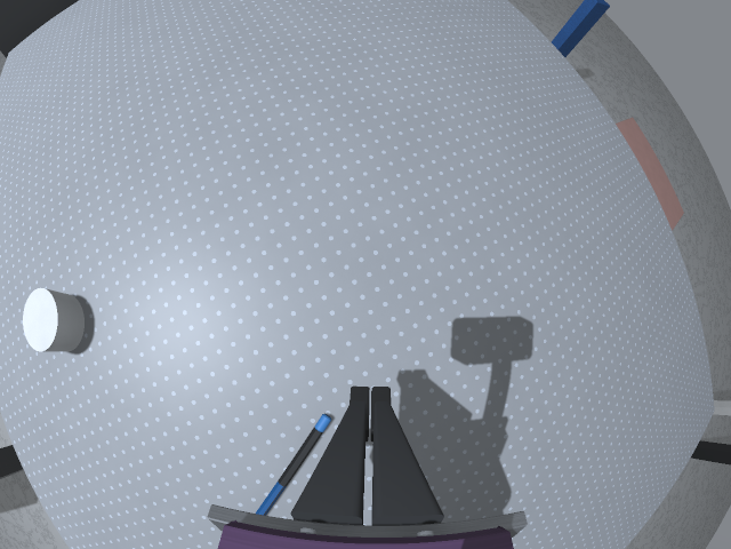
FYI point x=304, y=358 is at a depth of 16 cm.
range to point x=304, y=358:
16 cm
